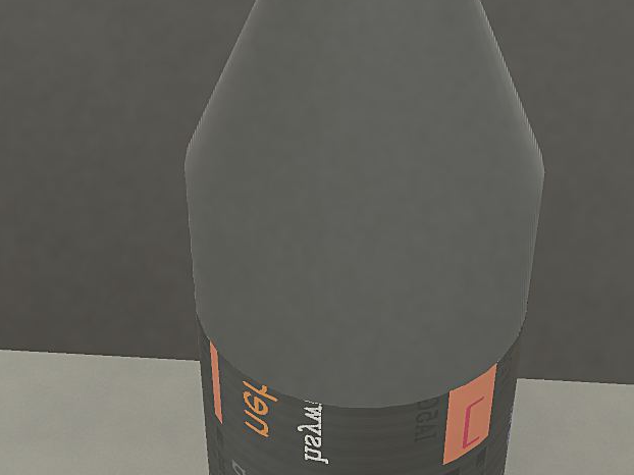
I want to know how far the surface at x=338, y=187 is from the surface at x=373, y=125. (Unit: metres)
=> 0.013 meters
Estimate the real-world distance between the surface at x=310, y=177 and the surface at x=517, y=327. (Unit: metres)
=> 0.068 meters
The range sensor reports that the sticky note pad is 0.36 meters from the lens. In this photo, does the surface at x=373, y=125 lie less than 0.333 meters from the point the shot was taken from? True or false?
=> true
